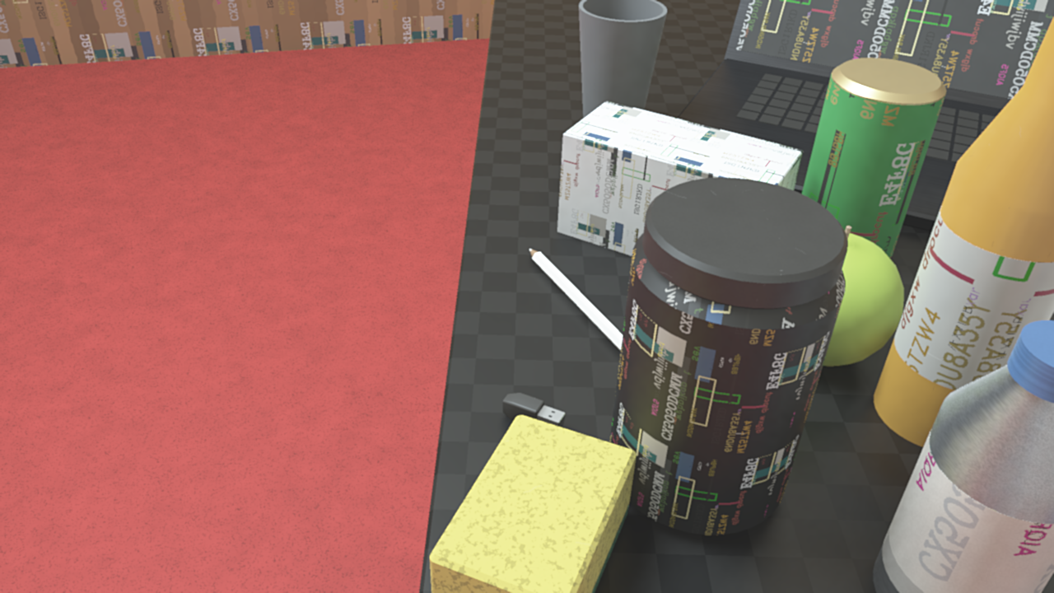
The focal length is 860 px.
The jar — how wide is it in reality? 8 cm
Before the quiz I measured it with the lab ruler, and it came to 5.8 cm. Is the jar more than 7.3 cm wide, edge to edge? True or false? False
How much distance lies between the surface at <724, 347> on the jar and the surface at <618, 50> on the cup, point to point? 29.8 cm
